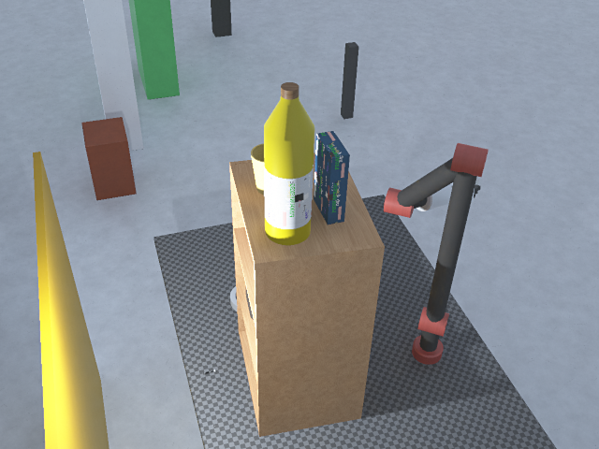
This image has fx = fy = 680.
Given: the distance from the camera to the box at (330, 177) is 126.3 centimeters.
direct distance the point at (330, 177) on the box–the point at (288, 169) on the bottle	11.5 centimeters
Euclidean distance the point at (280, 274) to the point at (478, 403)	72.2 centimeters
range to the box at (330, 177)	126.3 centimeters
